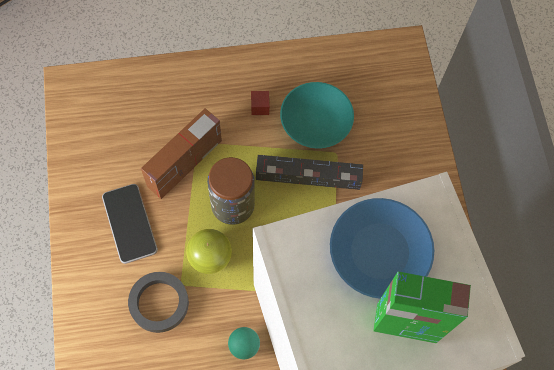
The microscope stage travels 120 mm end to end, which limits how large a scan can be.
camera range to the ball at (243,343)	1356 mm.
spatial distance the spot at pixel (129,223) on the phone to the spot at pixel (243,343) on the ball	325 mm.
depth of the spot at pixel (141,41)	2689 mm.
